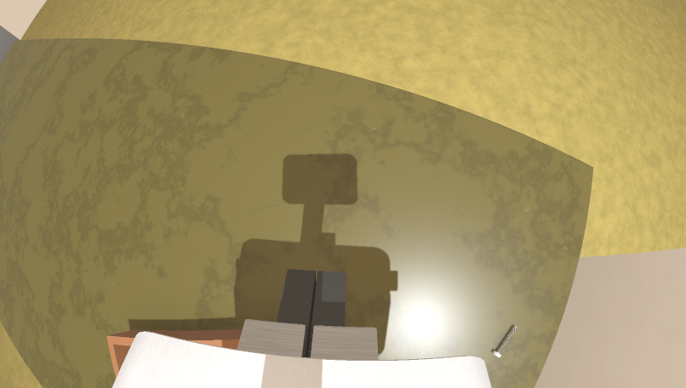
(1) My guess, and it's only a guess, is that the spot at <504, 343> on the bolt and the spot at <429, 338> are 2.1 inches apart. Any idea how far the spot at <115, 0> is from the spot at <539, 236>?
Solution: 105.5 inches
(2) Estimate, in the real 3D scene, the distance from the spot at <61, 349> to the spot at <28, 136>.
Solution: 13.8 inches
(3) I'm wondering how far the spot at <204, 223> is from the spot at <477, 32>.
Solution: 51 inches
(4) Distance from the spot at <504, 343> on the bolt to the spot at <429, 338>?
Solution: 2.4 inches
